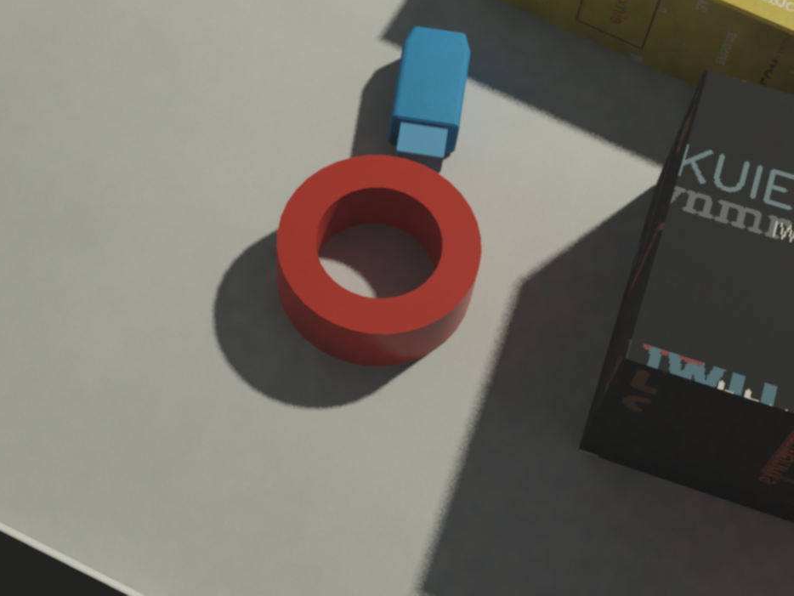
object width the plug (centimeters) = 2
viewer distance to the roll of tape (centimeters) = 41
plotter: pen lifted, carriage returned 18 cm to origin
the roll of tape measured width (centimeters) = 5
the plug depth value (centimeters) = 43
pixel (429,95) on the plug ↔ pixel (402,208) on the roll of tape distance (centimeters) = 3
